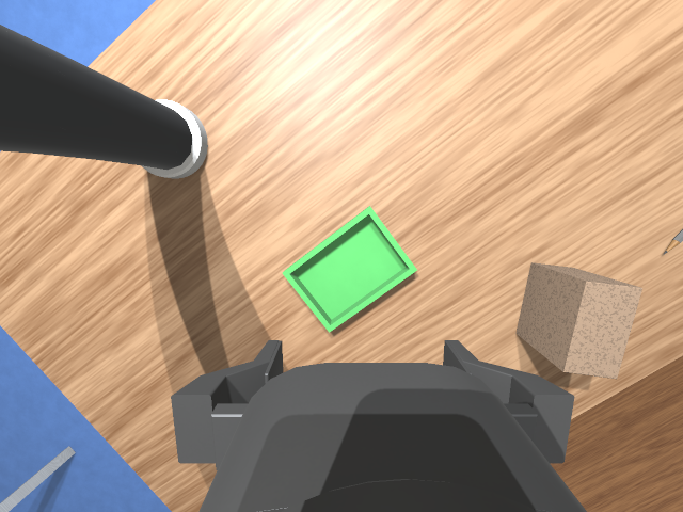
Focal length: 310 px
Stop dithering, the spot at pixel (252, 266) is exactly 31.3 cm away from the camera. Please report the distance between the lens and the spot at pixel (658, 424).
50 cm
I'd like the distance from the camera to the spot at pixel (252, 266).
31.3 cm
